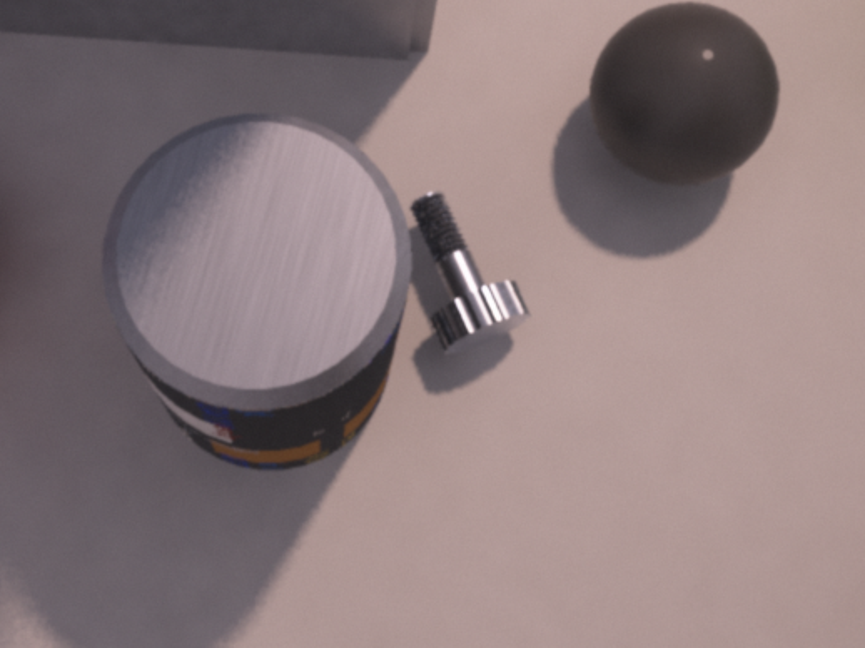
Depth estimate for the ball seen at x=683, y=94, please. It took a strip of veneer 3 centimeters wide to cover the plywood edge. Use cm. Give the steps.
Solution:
Physical size ≈ 5.5 cm
Edge pixels: (590, 94), (779, 94)
Size in the image = 779 − 590 = 189 px
Focal length ≈ 1330 px
Depth = focal length × physical size / size in the image = 1330 × 5.5 / 189 = 38.7 cm
